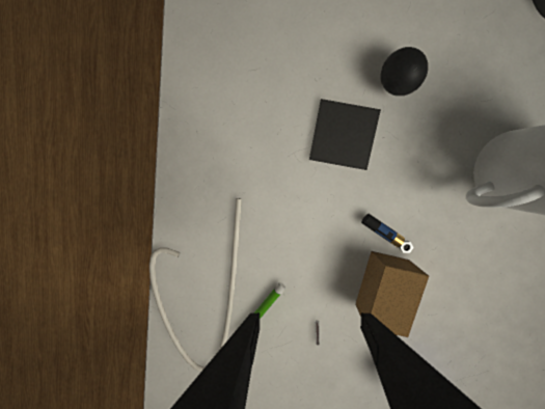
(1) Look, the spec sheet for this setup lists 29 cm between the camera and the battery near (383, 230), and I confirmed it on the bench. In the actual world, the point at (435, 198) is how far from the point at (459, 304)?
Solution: It comes to 14 cm.
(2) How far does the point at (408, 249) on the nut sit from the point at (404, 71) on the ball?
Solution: It comes to 19 cm.
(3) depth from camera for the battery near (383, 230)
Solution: That's 29 cm.
